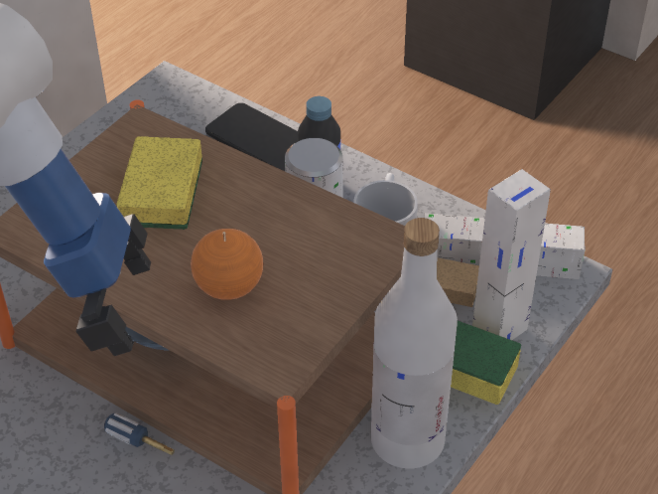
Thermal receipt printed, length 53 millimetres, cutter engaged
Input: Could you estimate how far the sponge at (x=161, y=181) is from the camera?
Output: Roughly 1242 millimetres.
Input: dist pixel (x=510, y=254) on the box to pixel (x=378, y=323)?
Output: Roughly 189 millimetres.
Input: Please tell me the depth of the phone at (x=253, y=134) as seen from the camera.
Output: Roughly 1588 millimetres.
